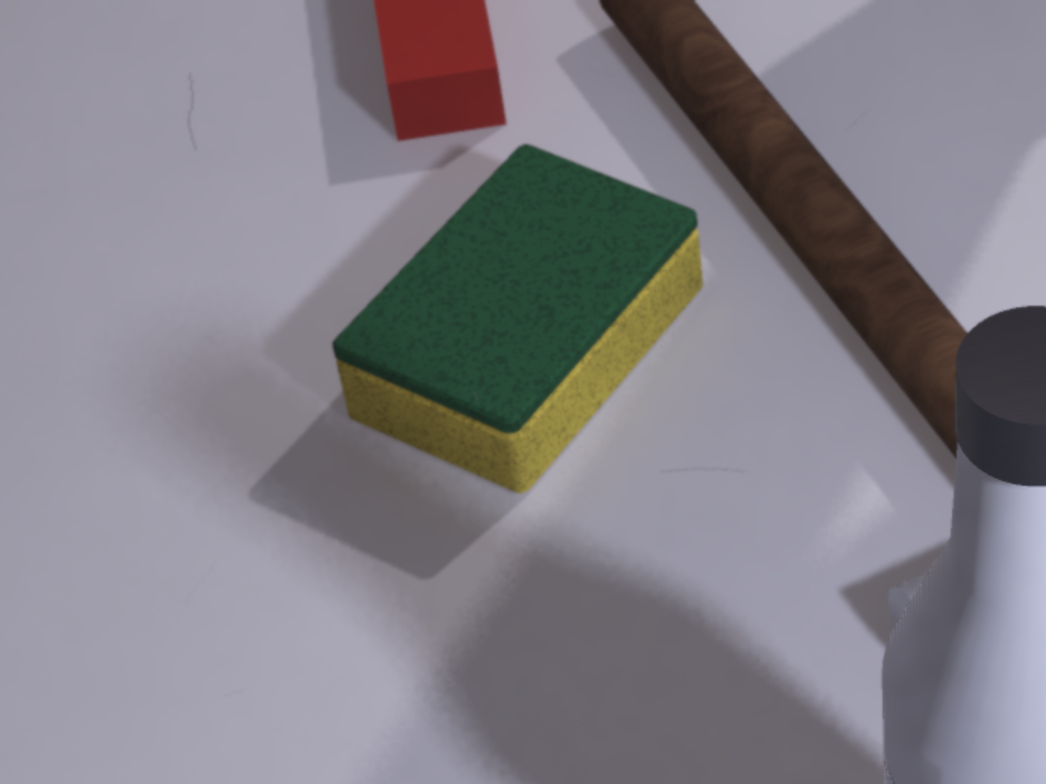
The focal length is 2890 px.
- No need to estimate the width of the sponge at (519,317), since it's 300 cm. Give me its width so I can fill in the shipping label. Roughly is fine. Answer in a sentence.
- It looks closer to 7 cm, so I'd double-check that 300 cm.
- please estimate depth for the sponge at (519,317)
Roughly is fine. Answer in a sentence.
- The camera is 82 cm from the sponge at (519,317).
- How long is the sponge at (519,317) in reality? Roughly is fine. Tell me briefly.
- About 10 cm.
